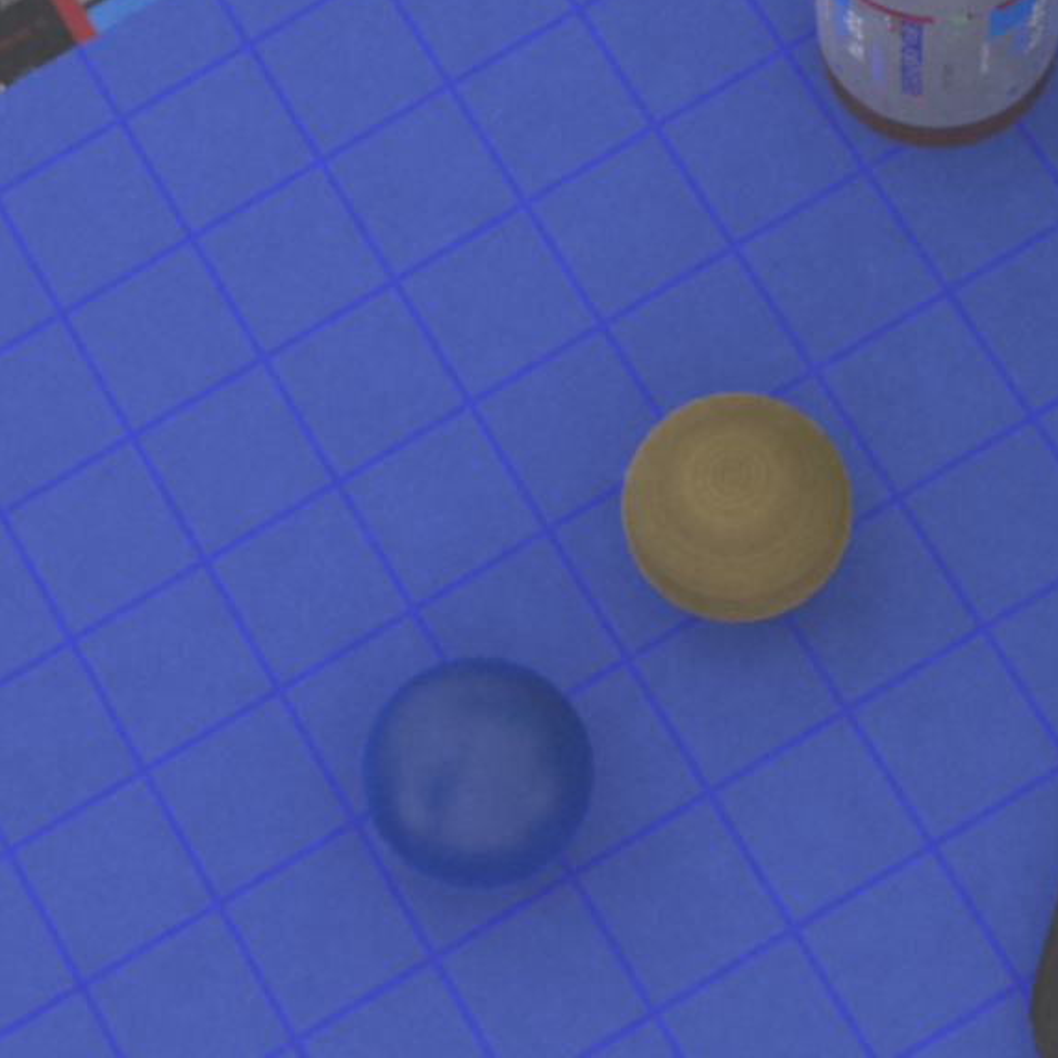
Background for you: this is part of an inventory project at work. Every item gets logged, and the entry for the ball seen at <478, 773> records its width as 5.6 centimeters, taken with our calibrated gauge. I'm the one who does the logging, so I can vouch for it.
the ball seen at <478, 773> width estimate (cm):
5.6
